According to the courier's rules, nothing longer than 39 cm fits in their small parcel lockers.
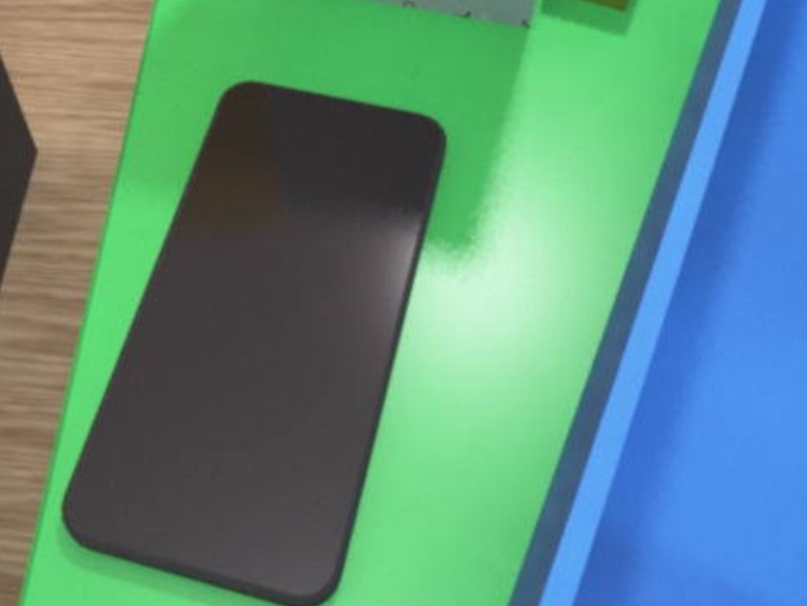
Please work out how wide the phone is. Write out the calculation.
Distance ≈ 32.0 cm
Endpoints: (137, 307), (392, 369)
Apparent span = √((392 − 137)² + (369 − 307)²) = 262 px
Focal length ≈ 1120 px
Physical span = distance × apparent span / focal length = 32.0 × 262 / 1120 = 7.5 cm
